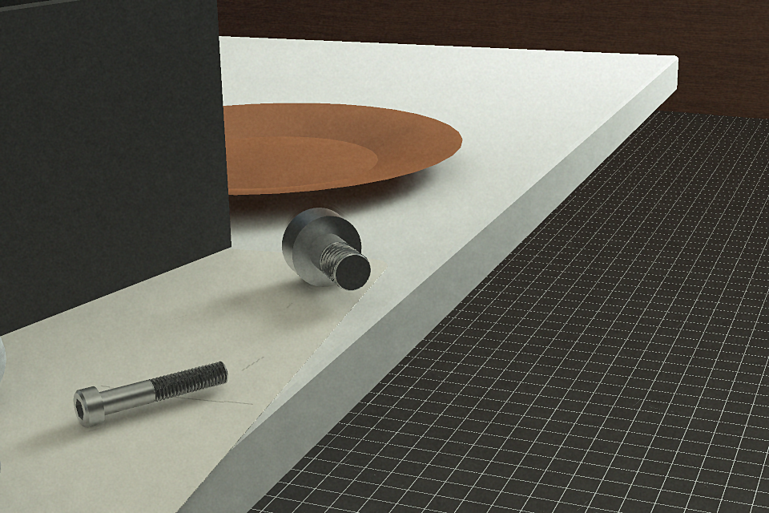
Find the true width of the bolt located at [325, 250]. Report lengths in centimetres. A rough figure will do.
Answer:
Approx. 3 cm.
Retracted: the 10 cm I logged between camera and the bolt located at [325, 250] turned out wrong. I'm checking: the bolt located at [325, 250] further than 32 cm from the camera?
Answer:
Yes.
